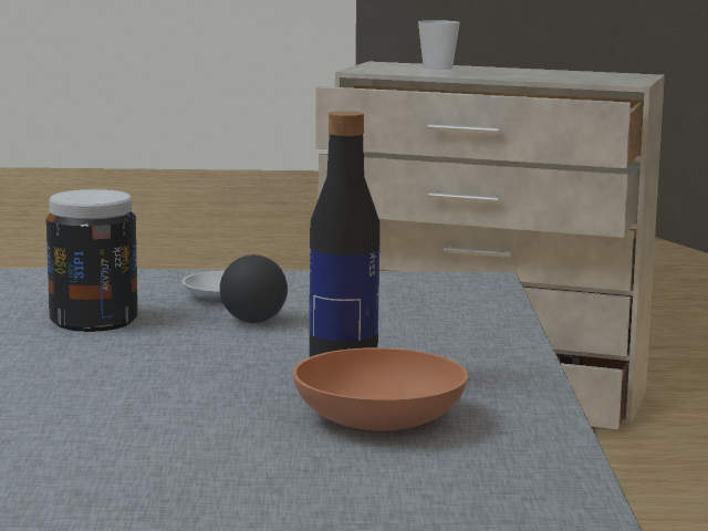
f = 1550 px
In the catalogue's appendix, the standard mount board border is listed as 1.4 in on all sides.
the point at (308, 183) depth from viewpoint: 225.4 in.
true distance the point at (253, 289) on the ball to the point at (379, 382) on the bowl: 9.3 in.
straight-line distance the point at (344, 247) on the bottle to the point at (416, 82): 81.8 in.
